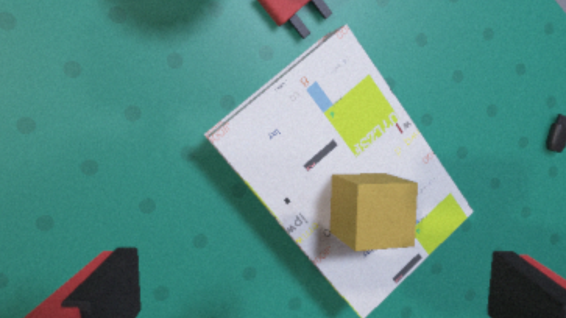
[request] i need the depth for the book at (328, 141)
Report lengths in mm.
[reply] 270 millimeters
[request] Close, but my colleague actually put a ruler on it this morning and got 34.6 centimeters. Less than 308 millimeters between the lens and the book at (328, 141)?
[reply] nope
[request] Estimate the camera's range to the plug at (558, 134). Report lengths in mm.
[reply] 455 millimeters
